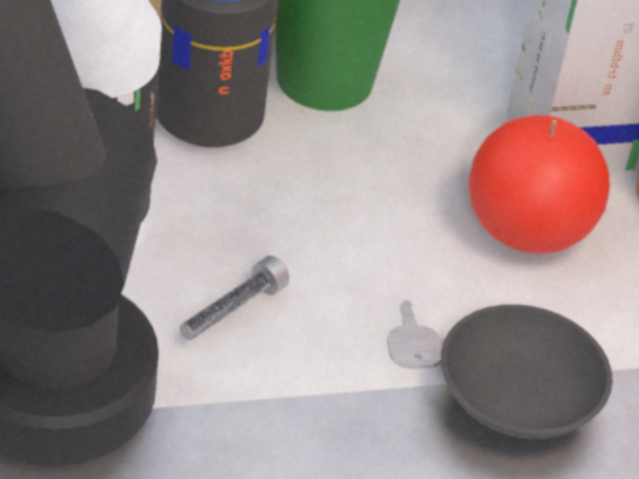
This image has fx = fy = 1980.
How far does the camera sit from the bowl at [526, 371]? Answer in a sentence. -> The bowl at [526, 371] sits 40.2 inches from the camera.
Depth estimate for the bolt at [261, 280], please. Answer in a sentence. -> The distance between the lens and the bolt at [261, 280] is 40.7 inches.
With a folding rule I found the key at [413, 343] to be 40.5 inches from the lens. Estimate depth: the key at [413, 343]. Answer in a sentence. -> In camera coordinates, the key at [413, 343] has a depth of 40.5 inches.
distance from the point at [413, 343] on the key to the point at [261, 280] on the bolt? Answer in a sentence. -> The direct distance between the point at [413, 343] on the key and the point at [261, 280] on the bolt works out to 3.4 inches.
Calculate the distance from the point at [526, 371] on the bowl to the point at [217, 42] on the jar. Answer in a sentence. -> Between the point at [526, 371] on the bowl and the point at [217, 42] on the jar, the distance is 9.5 inches.
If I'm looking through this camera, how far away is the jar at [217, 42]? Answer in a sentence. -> The jar at [217, 42] sits 41.9 inches from the camera.
